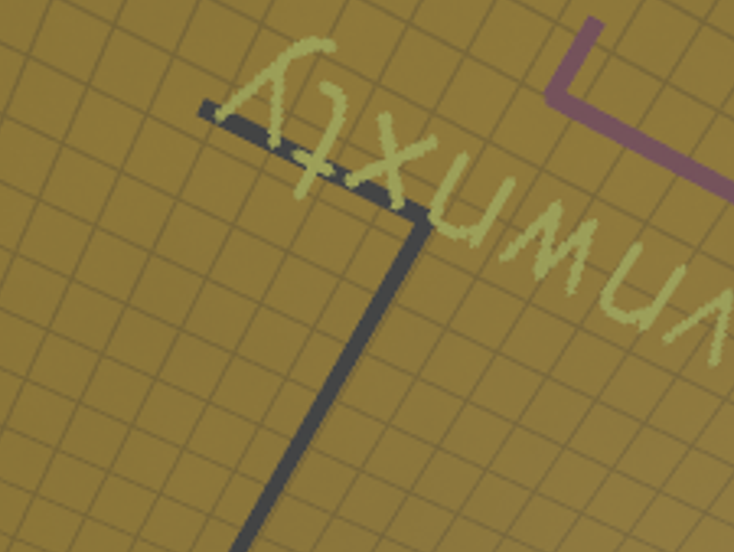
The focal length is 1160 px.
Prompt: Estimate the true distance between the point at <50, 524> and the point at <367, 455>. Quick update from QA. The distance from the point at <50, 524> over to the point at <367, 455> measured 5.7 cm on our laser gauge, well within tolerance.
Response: 5.7 cm

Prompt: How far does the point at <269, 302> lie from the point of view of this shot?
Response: ~18.8 cm

